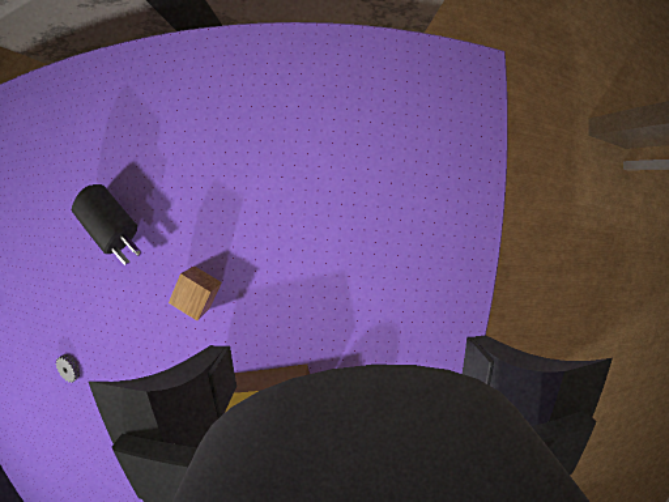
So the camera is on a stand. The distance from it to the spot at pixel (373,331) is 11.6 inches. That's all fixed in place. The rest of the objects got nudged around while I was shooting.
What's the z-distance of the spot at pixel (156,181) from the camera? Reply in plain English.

The depth of the spot at pixel (156,181) is 10.6 inches.

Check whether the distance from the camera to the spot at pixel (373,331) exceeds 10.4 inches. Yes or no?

yes

